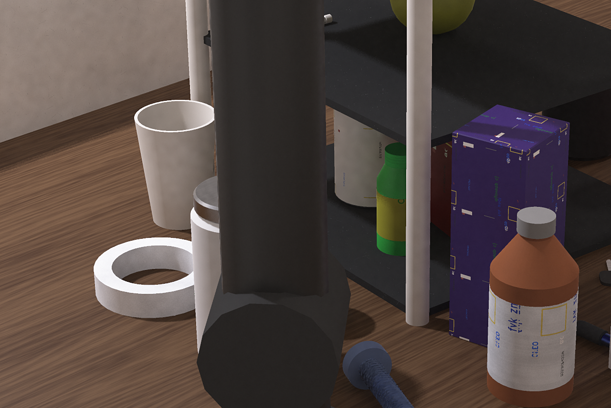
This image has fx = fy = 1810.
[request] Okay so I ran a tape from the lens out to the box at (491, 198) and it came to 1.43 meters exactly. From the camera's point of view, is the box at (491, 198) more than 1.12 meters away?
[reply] yes
